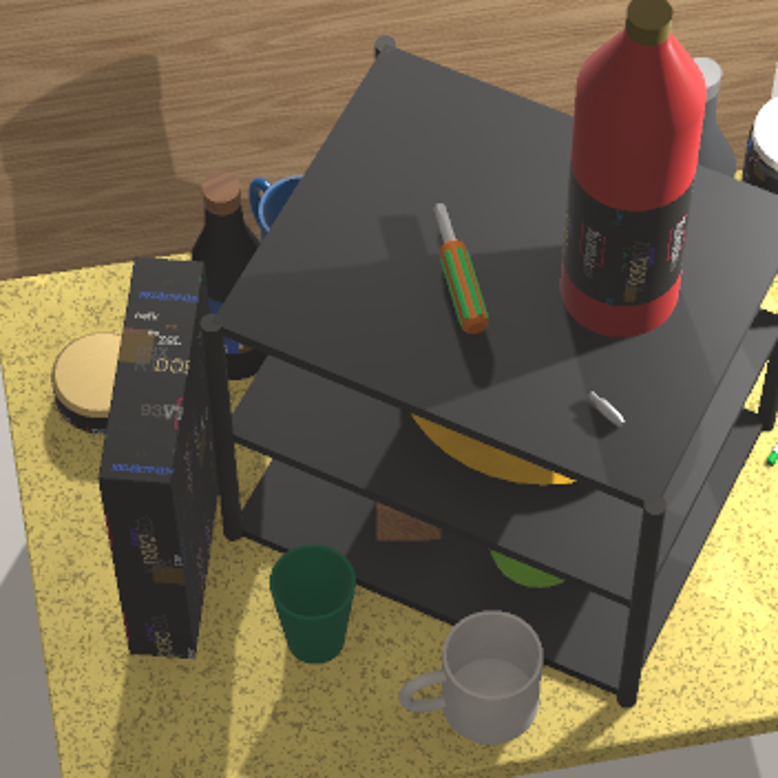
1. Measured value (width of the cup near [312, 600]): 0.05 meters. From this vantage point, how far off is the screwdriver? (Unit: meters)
About 1.77 meters
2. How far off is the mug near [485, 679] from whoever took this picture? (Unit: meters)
About 1.94 meters
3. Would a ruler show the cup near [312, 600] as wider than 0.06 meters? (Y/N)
N
